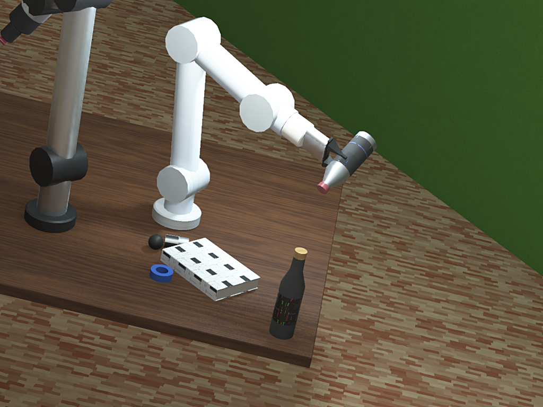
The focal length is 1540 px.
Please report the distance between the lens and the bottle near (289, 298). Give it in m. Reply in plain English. Relative to the camera, the bottle near (289, 298) sits at a depth of 3.64 m.
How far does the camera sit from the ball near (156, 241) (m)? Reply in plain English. Measured from the camera, the ball near (156, 241) is 3.93 m away.
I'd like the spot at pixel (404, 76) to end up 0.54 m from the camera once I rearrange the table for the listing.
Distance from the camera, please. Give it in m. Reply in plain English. The distance between the lens and the spot at pixel (404, 76) is 6.7 m.
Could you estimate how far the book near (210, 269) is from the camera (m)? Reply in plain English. The range from the camera to the book near (210, 269) is 3.86 m.
